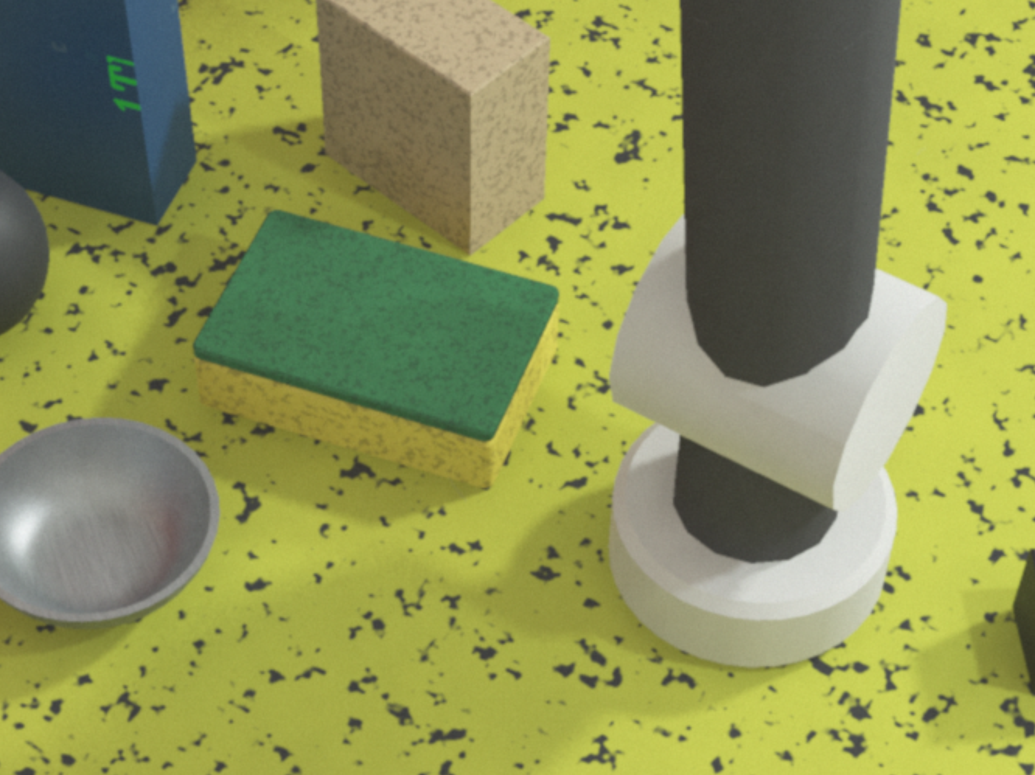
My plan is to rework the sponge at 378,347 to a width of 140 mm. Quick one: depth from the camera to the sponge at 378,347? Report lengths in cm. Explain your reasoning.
Real span ≈ 7.8 cm
Opposite edges: (344, 447), (404, 244)
Apparent span = √((404 − 344)² + (447 − 244)²) = 212 px
Focal length ≈ 2510 px
Distance = focal length × real span / apparent span = 2510 × 7.8 / 212 = 92.3 cm
